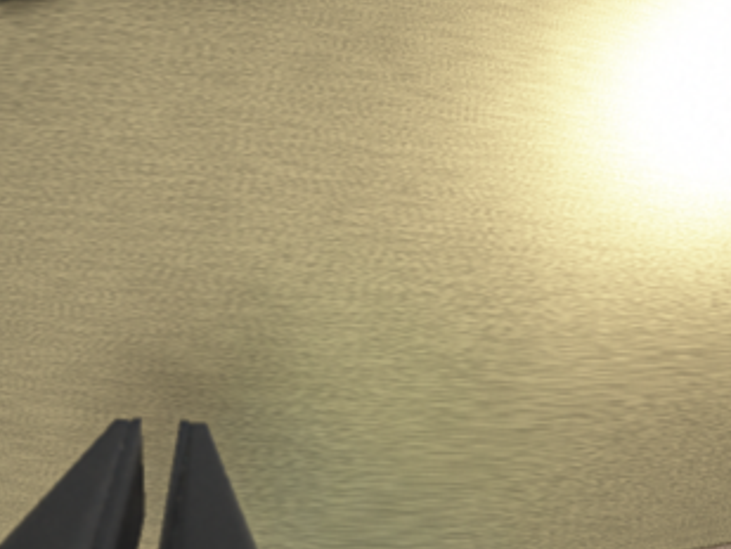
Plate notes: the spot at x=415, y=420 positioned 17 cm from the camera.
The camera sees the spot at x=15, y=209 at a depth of 15.3 cm.
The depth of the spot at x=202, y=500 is 5.3 cm.
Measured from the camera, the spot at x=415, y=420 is 17 cm away.
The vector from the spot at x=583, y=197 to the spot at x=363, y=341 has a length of 7.6 cm.
